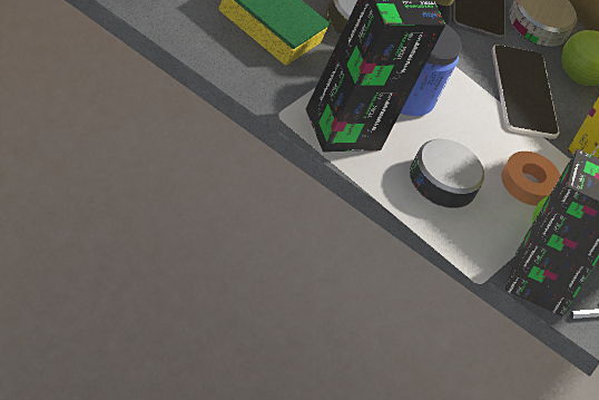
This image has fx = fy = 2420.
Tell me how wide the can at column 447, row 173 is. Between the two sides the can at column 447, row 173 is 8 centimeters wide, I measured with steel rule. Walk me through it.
Real span ≈ 8.0 cm (from the question)
No estimate is needed, so the answer is 8.0 cm.
